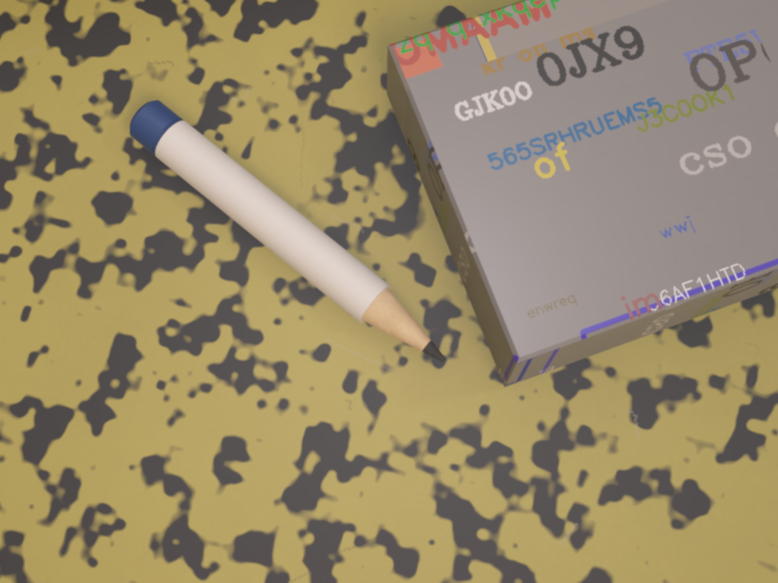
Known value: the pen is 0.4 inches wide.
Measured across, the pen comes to 0.4 inches.
